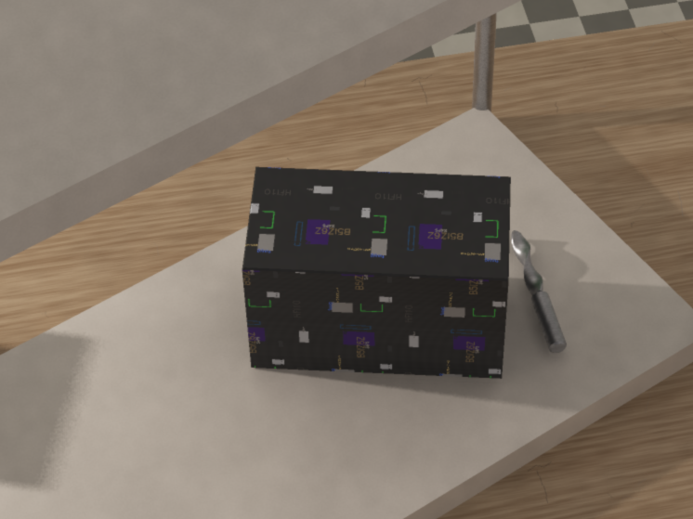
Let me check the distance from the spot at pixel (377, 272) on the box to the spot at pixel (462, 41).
141.2 centimeters
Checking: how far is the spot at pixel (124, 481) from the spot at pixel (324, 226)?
14.9 centimeters
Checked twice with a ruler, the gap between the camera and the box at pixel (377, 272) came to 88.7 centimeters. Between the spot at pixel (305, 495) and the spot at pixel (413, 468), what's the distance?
5.2 centimeters
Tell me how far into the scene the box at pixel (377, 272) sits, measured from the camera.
88.7 centimeters
